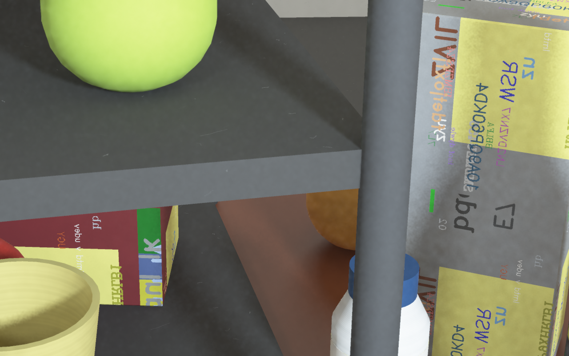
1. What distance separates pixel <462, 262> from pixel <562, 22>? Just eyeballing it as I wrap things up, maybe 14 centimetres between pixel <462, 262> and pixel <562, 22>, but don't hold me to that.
That's roughly 12 centimetres.
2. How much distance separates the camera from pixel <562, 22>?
It's 50 centimetres away.
